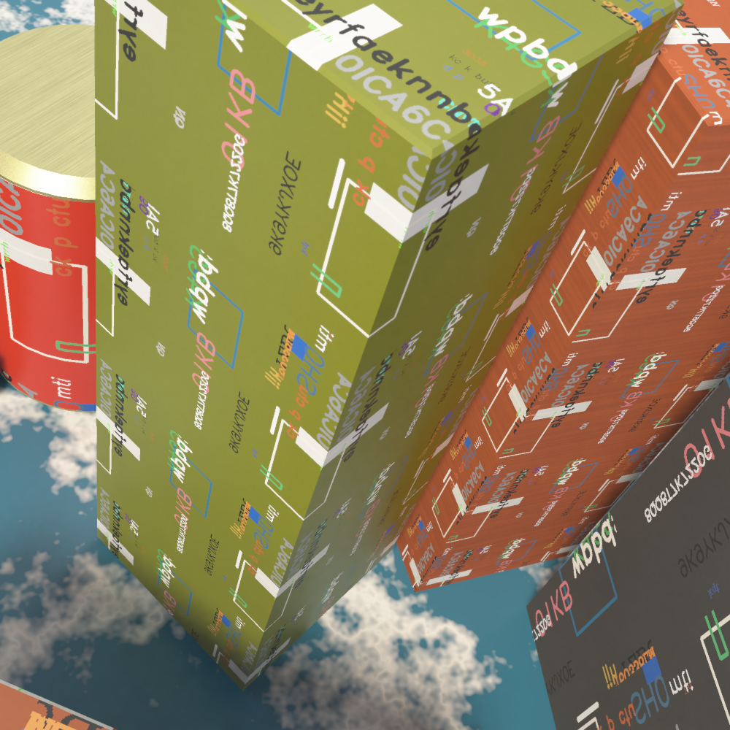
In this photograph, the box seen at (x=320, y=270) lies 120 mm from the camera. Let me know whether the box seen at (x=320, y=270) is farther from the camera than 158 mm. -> nope
